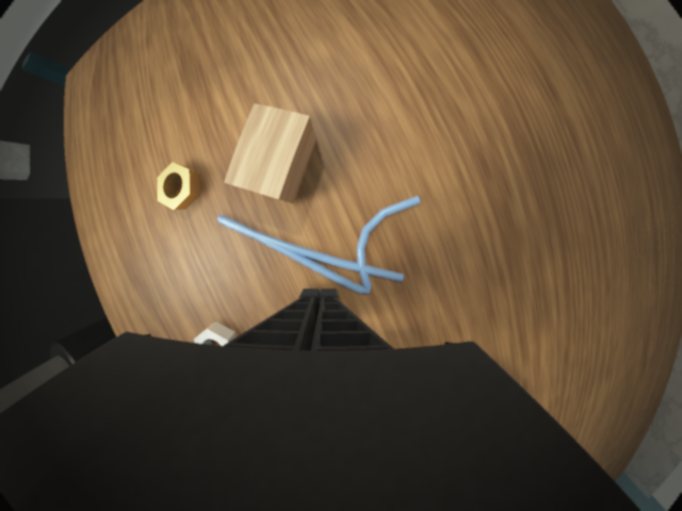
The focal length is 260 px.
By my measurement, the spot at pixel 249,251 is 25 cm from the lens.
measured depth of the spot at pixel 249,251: 25 cm
